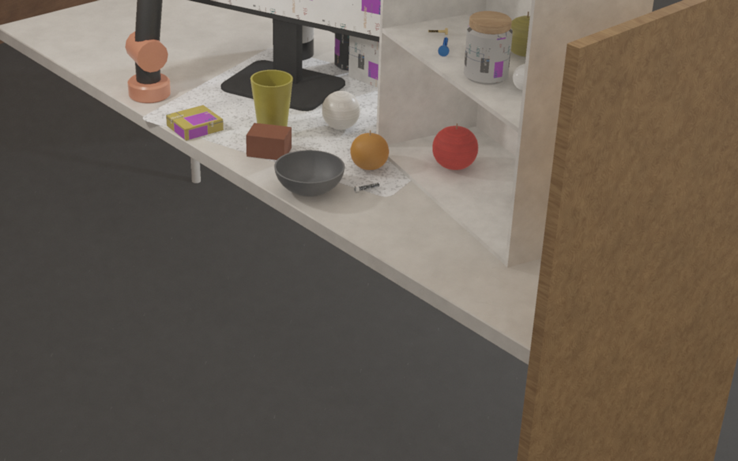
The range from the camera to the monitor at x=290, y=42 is 2.45 m.
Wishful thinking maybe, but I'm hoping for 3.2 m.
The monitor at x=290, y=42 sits 2.45 m from the camera.
